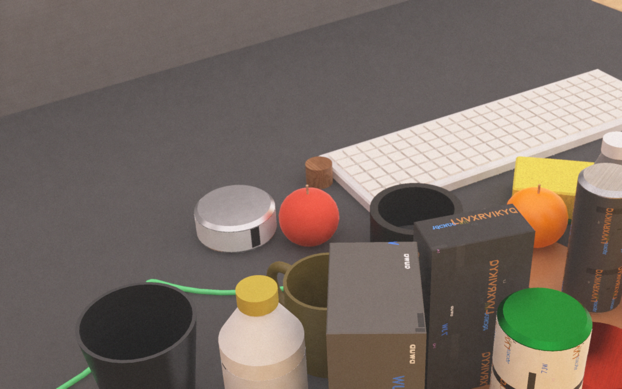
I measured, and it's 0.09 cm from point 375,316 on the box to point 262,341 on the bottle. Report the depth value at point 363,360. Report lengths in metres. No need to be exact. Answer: About 0.58m
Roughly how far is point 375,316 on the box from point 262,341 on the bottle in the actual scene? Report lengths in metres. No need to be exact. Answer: It looks closer to 0.09m, so I'd double-check that 0.09 cm.
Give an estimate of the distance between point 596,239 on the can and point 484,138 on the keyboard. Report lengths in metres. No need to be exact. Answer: About 0.31m
